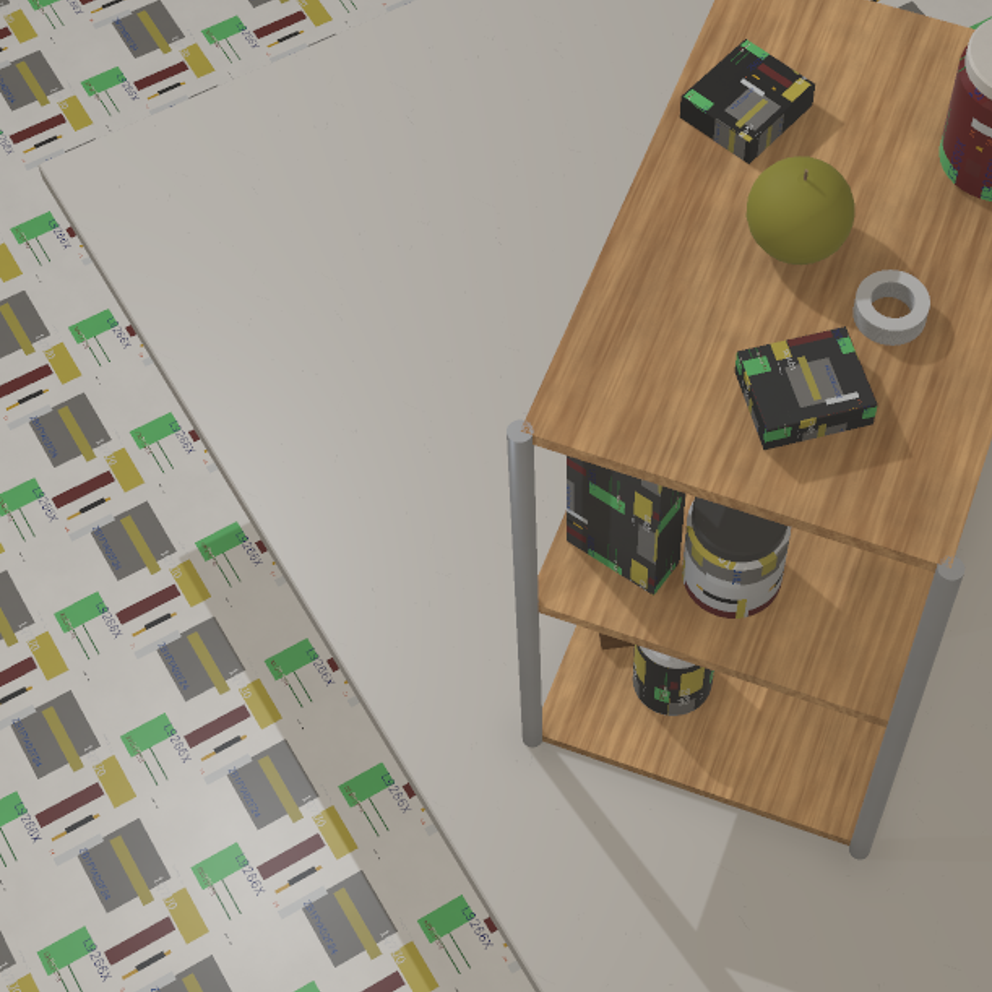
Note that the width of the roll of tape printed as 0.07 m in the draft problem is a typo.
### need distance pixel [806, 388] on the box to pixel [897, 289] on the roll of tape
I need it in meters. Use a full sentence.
Going straight from pixel [806, 388] on the box to pixel [897, 289] on the roll of tape covers 0.12 m.

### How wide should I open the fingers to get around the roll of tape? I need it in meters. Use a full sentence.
In reality, the roll of tape is 0.05 m wide.

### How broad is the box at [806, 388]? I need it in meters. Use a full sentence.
In reality, the box at [806, 388] is 0.09 m wide.

